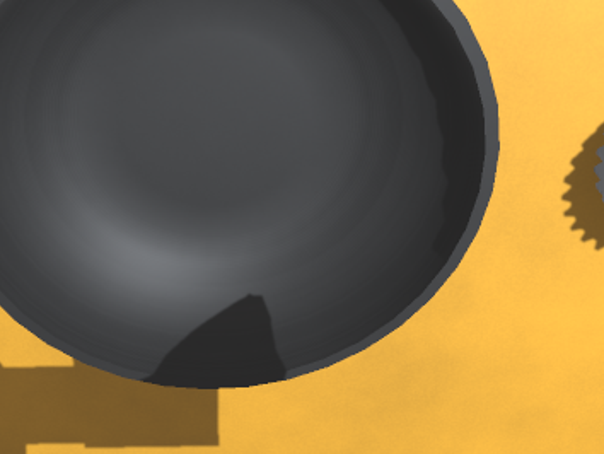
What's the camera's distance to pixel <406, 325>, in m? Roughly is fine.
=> 0.26 meters
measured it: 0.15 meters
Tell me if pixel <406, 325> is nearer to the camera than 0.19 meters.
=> yes
